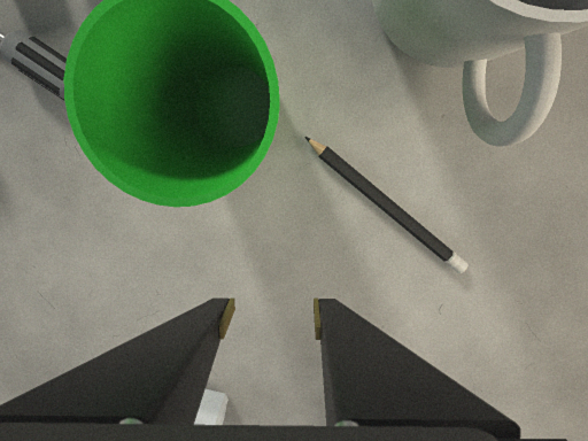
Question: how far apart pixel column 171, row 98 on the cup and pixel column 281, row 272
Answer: 4.5 in

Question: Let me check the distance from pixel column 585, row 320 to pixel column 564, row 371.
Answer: 1.3 in

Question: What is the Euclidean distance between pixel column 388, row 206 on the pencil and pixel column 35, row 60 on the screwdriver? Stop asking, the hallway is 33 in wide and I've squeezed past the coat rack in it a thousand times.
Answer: 7.8 in

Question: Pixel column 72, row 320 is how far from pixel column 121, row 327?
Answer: 1.2 in

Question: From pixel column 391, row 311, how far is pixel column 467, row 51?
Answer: 5.9 in

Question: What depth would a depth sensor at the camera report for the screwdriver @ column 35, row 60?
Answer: 8.6 in

